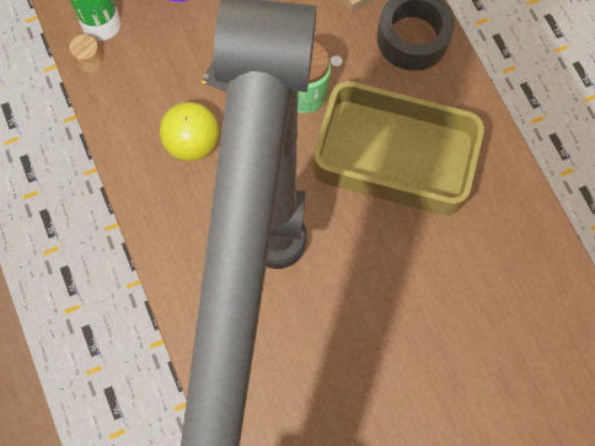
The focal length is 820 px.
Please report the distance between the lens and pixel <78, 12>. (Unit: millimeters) 1205mm
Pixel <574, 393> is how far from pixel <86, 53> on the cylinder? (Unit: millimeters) 847mm
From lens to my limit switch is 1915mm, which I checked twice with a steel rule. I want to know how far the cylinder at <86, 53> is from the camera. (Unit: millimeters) 1213mm
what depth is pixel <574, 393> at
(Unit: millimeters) 1110mm
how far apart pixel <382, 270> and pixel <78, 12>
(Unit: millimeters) 582mm
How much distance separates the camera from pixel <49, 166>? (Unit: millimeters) 1980mm
